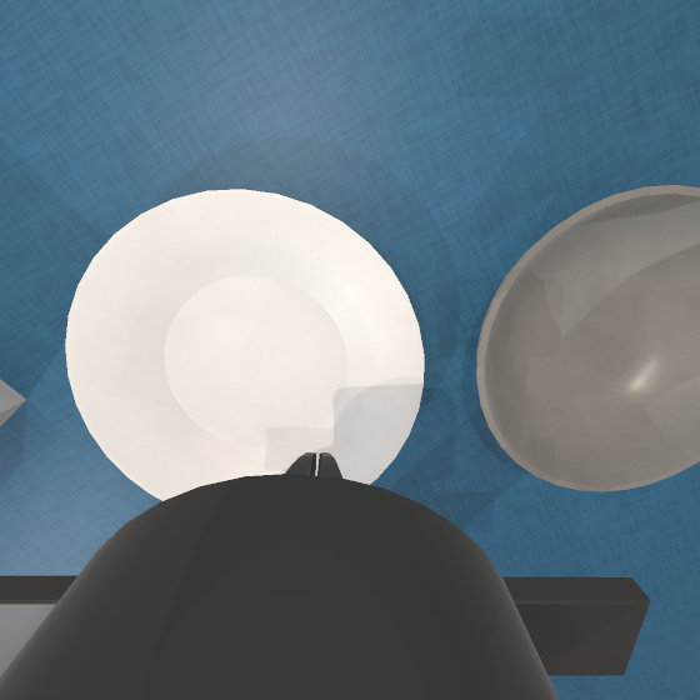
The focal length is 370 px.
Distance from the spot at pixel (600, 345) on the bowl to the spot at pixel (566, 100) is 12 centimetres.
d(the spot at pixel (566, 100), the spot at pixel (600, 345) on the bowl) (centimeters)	12
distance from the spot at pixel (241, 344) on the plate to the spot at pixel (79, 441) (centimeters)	11.1
